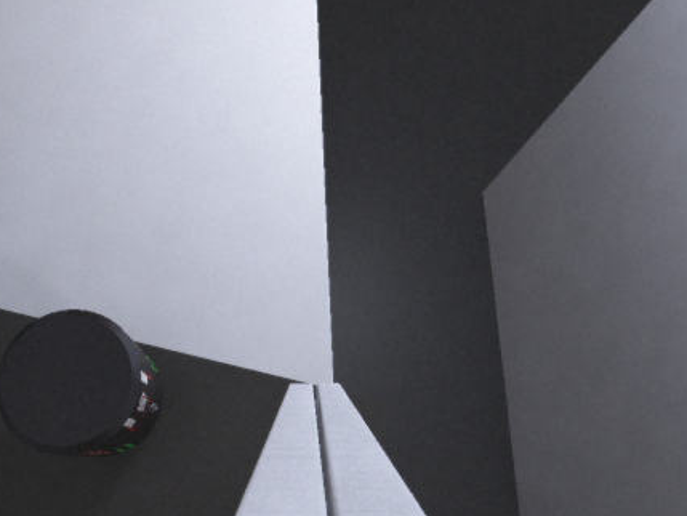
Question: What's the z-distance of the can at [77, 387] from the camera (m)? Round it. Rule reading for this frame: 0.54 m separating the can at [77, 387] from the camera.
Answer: That's 0.54 m.

